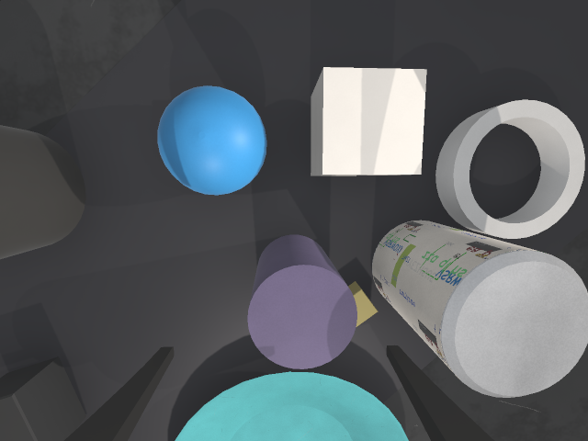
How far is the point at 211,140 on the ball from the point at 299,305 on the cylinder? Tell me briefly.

roughly 9.9 centimetres

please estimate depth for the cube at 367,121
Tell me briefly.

Roughly 17.1 centimetres from the viewpoint.

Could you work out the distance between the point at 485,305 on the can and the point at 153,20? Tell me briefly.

About 26.8 centimetres, straight-line.

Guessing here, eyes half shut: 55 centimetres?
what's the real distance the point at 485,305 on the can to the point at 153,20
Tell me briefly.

Looks like 26.8 centimetres.

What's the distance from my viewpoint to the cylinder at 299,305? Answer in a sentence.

The cylinder at 299,305 sits about 15.6 centimetres away.

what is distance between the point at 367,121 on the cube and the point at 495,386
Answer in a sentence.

I get 14.7 centimetres.

